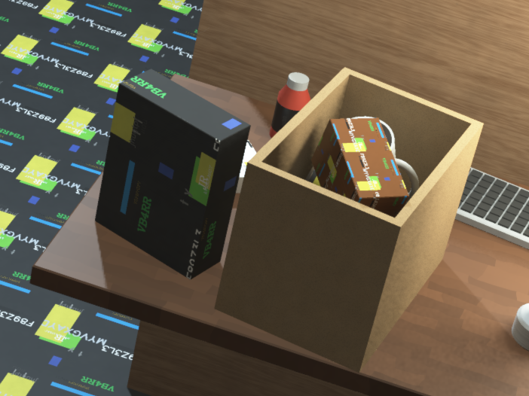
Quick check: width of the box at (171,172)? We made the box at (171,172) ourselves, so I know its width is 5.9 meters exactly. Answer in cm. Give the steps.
5.9 meters can't be right, so I'll go by the picture.
Depth ≈ 226.5 cm
Opposite edges: (105, 159), (235, 188)
Apparent size = √((235 − 105)² + (188 − 159)²) = 133 px
Focal length ≈ 1800 px
Physical size = depth × apparent size ÷ focal length = 226.5 × 133 ÷ 1800 = 16.7 cm
